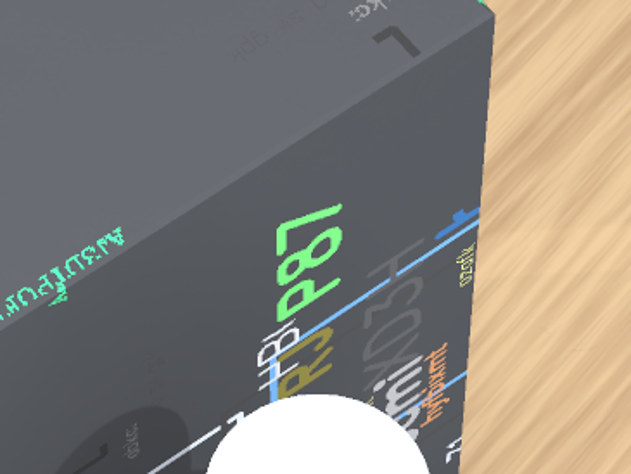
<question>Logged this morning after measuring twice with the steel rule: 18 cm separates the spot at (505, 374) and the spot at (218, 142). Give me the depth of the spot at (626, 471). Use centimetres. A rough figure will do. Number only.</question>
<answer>65</answer>
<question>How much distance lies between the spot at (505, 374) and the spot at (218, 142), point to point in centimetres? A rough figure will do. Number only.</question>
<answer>18</answer>
